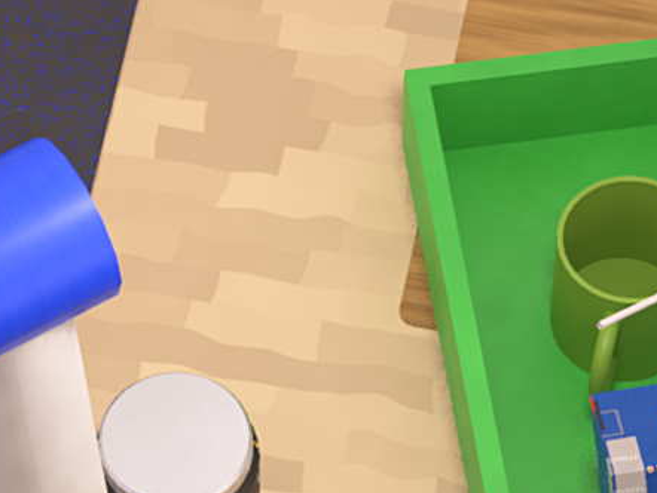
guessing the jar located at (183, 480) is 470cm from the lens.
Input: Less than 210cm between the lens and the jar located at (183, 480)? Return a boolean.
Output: false
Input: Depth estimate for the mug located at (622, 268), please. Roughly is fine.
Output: 279cm
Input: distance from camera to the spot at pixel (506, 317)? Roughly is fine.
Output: 277cm
